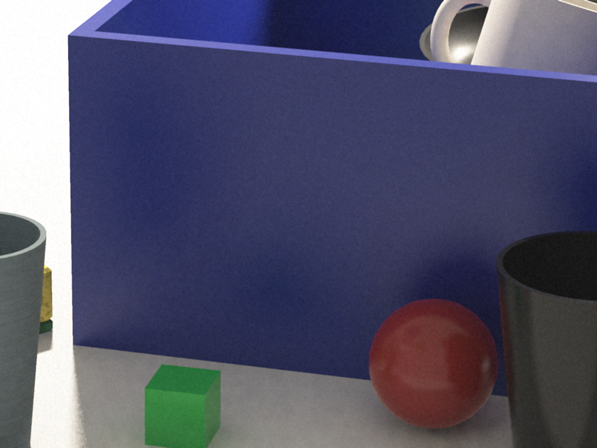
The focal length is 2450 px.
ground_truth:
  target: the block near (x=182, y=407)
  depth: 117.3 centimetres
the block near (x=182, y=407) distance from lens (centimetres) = 117.3
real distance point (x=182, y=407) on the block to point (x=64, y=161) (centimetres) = 43.1
